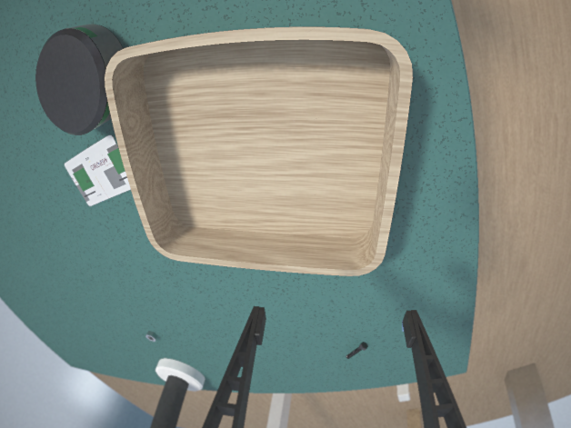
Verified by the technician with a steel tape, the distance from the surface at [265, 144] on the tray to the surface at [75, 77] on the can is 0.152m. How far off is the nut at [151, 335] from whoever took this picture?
Roughly 0.414m.
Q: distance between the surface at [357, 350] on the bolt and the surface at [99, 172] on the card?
Roughly 0.348m.
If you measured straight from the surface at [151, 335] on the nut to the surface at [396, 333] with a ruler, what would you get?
Roughly 0.347m.
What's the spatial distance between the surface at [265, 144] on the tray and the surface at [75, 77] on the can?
0.152m.
